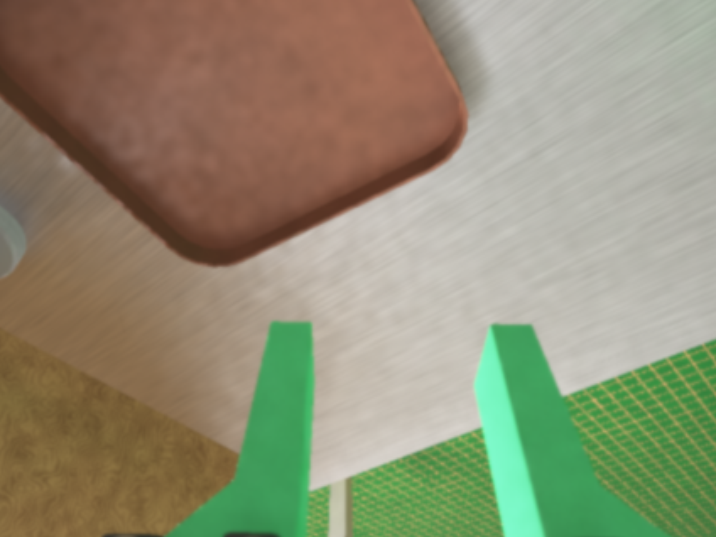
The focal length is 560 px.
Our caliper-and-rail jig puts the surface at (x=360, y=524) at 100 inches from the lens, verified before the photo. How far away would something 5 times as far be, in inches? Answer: 500 inches
